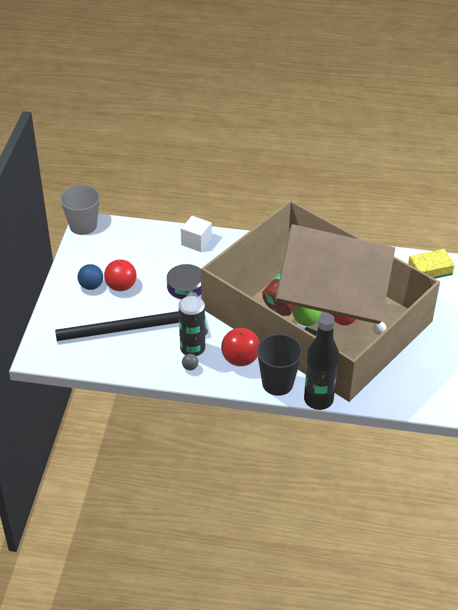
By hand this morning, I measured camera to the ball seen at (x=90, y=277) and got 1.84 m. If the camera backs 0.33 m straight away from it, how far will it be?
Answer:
2.17 m
